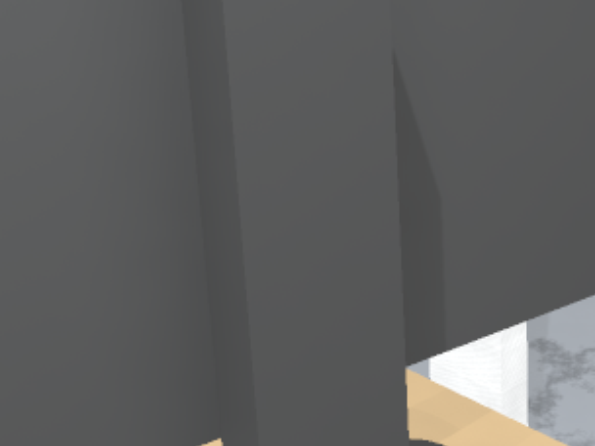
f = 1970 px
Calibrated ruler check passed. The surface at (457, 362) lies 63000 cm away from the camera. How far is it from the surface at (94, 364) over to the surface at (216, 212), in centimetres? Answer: About 6 cm
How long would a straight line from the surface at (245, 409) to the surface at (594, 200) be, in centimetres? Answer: About 15.5 cm
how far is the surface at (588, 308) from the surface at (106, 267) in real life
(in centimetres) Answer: About 208.8 cm
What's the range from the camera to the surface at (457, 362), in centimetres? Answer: That 63000 cm doesn't fit this picture. I'd estimate 207 cm.
